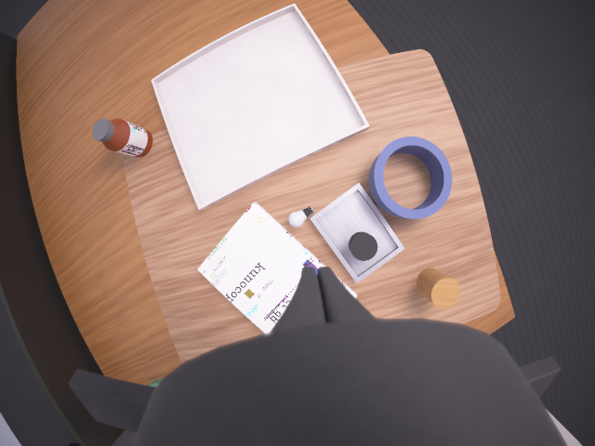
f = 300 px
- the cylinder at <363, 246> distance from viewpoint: 34.3 cm.
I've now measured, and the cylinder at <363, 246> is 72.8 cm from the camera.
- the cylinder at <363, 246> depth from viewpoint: 72.8 cm.
